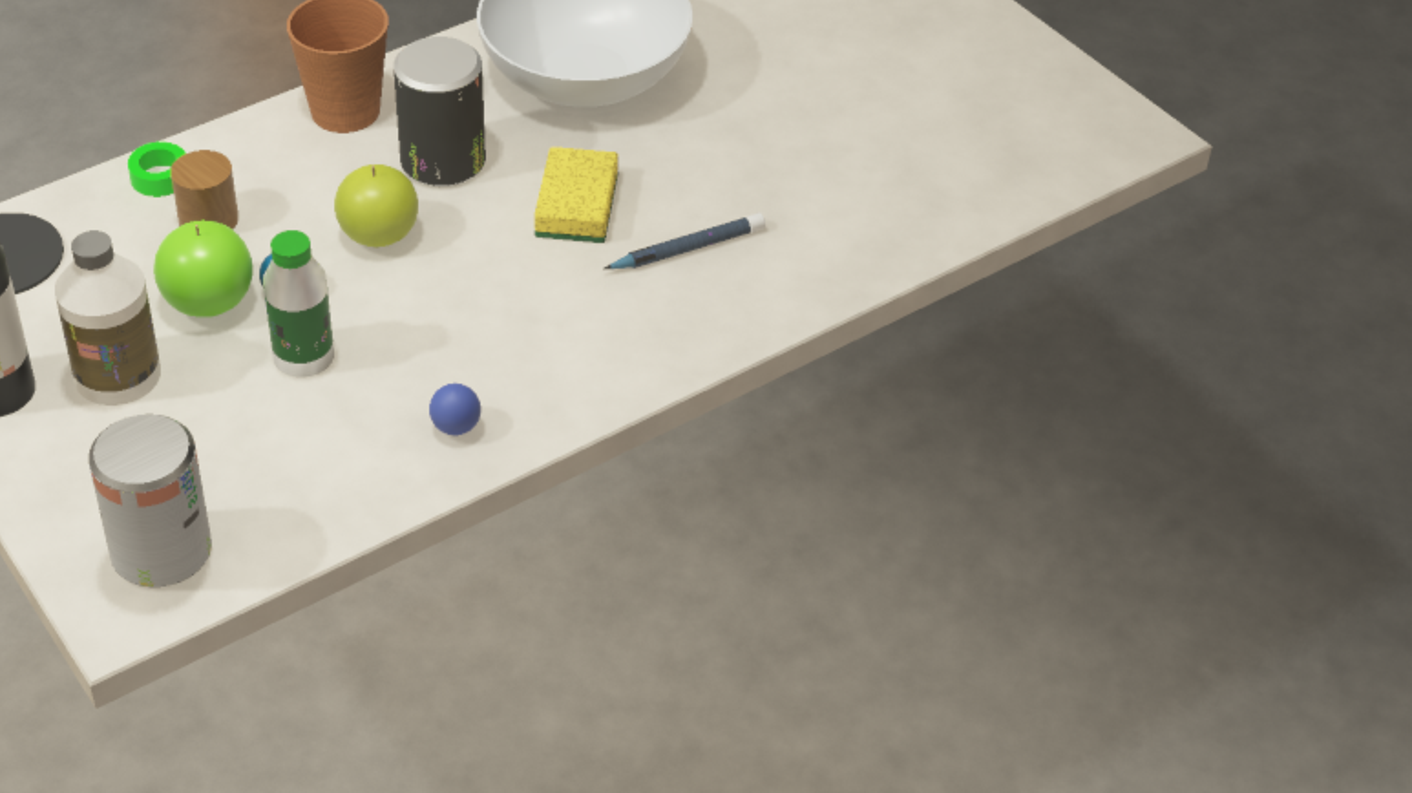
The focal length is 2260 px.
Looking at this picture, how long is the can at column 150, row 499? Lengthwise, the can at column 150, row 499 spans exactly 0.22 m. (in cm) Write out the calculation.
True size ≈ 22.0 cm, as given
Answer: 22.0 cm
